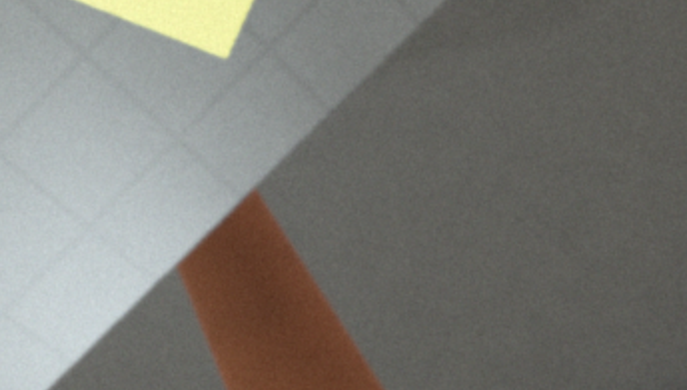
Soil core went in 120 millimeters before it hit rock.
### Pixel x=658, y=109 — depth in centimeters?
Approx. 148.5 cm

